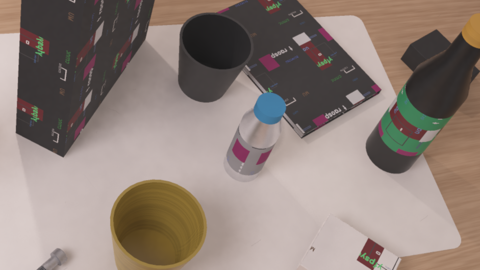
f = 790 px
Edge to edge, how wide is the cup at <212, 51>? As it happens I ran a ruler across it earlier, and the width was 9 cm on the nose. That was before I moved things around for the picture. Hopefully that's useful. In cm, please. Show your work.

Physical size ≈ 9.0 cm, as given
Answer: 9.0 cm
